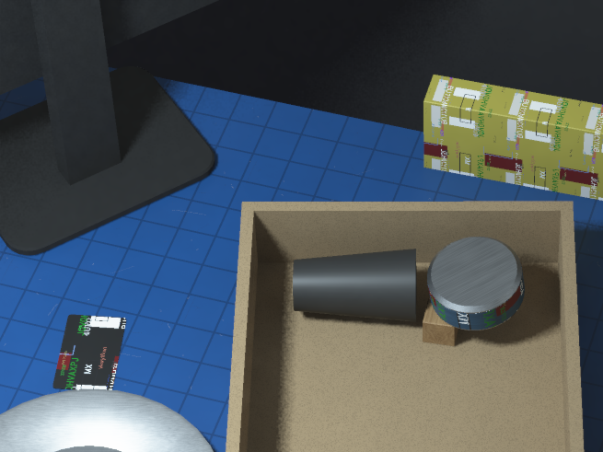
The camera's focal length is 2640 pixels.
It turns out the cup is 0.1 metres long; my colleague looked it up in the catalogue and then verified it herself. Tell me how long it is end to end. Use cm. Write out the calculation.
True size ≈ 10.0 cm (your figure)
Answer: 10.0 cm
